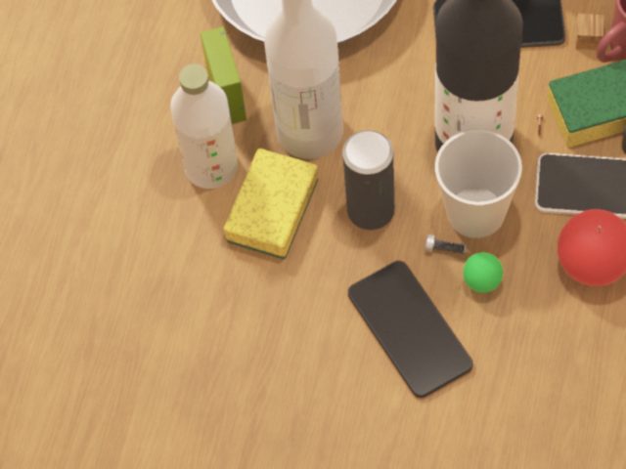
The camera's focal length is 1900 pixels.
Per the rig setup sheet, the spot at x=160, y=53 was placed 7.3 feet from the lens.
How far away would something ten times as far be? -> 73 feet.
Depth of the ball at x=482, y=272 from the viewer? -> ~6.6 feet.
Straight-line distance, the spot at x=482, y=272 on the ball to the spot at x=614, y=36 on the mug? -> ~1 foot.
